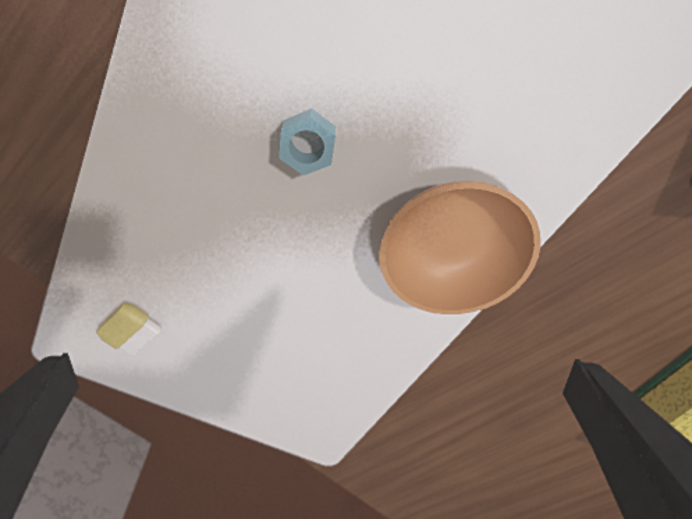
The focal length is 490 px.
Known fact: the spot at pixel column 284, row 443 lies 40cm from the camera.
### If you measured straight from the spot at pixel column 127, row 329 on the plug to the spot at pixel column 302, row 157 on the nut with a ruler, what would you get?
Around 16.9cm

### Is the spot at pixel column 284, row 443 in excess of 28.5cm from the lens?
Yes

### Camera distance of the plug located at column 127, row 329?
Around 31.6cm

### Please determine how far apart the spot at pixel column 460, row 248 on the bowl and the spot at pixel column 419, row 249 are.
Around 2.3cm

